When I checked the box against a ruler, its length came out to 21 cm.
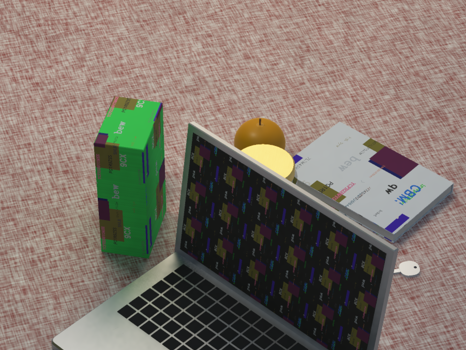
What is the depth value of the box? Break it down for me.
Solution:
True size ~ 21.0 cm (as stated)
Edge pixels: (127, 98), (132, 256)
Size in pixels = sqrt((132 - 127)**2 + (256 - 98)**2) = 158 px
Focal length ~ 1600 px
Distance from the camera = focal length * true size / size in pixels = 1600 * 21.0 / 158 = 212.7 cm
